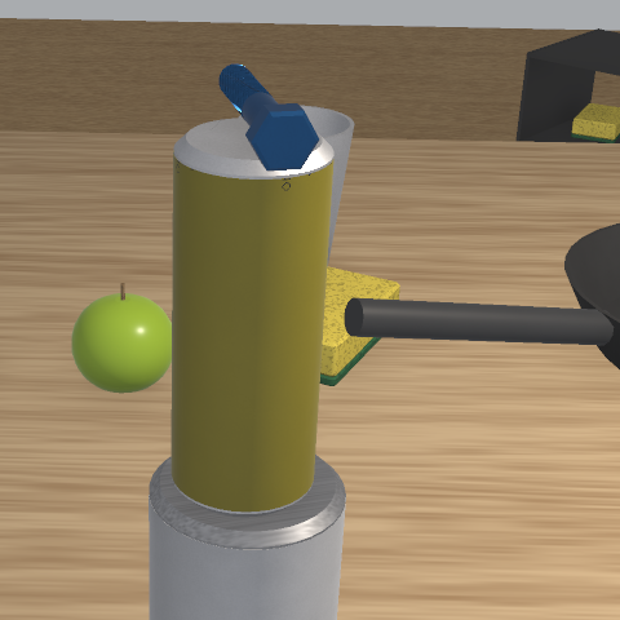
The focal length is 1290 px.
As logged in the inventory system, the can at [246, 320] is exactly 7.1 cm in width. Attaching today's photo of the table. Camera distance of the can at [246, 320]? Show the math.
Physical size ≈ 7.1 cm (from the question)
Endpoints: (171, 316), (322, 318)
Apparent size = √((322 − 171)² + (318 − 316)²) = 151 px
Distance from the camera = focal length × physical size ÷ apparent size = 1290 × 7.1 ÷ 151 = 60.7 cm
